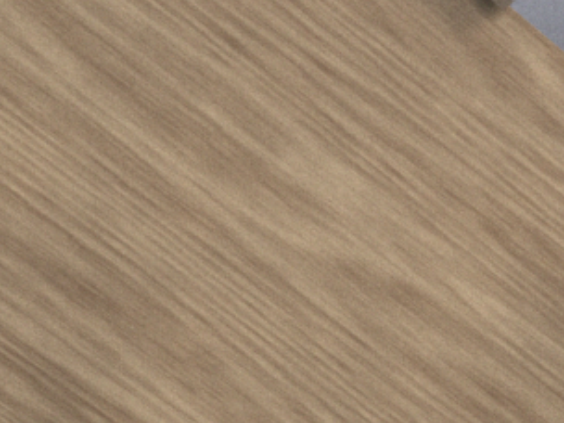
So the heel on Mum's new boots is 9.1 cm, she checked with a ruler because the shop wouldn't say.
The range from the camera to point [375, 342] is 22 cm.
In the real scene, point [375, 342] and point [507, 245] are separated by 4.5 cm, point to point.
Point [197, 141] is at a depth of 21 cm.
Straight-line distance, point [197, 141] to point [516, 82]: 8.4 cm.
